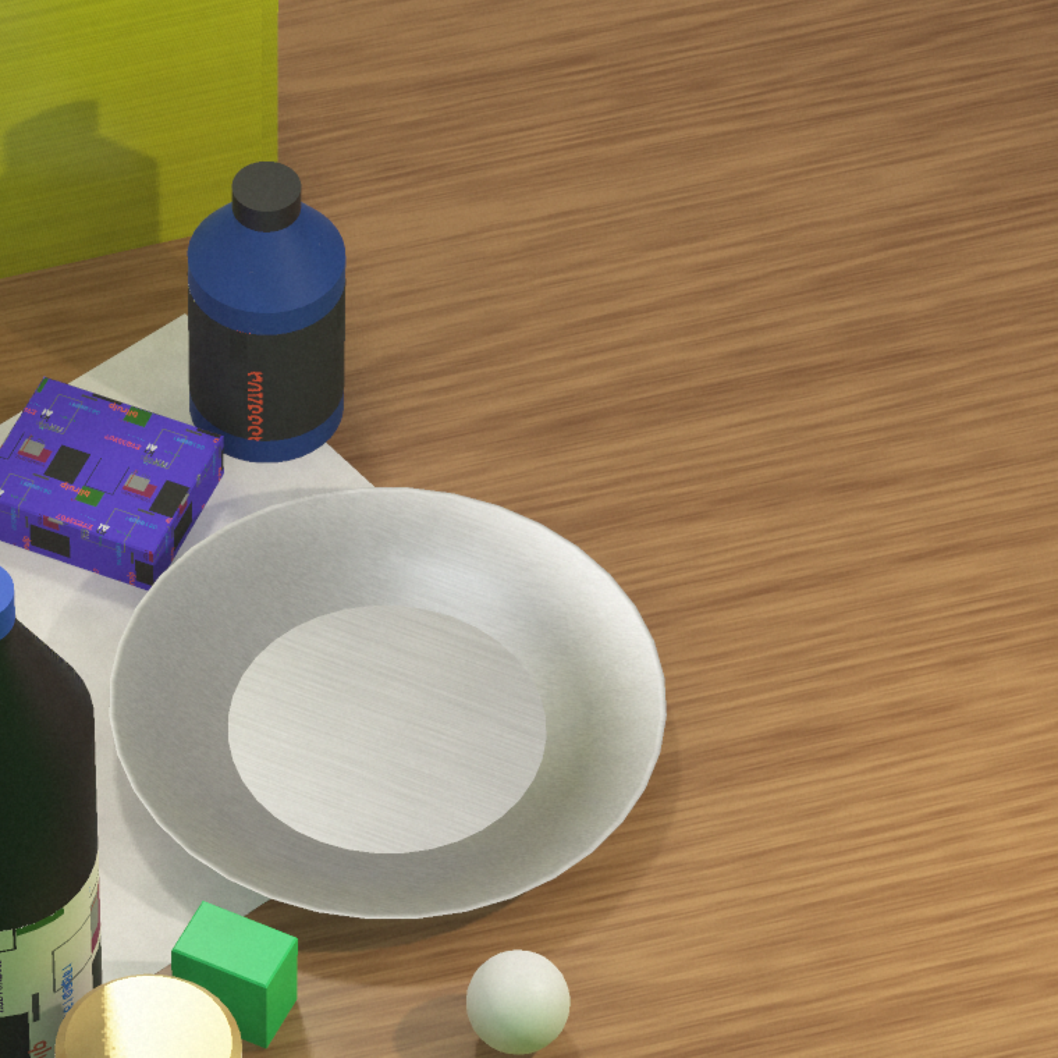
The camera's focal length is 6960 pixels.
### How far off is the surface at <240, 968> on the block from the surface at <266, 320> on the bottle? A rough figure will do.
1 foot

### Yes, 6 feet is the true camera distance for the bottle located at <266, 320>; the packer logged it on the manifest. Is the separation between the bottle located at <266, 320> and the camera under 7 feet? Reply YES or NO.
YES

